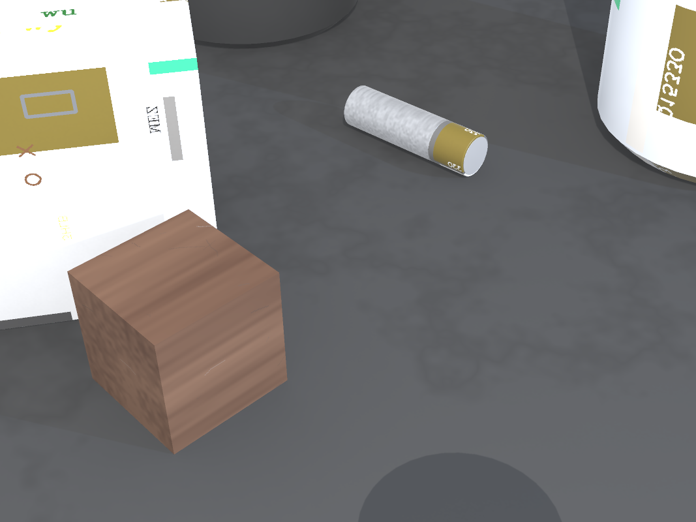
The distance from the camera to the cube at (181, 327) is 237mm.
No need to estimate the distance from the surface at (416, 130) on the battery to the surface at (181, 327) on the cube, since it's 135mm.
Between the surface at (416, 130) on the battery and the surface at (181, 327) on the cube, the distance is 135mm.
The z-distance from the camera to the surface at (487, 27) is 425mm.
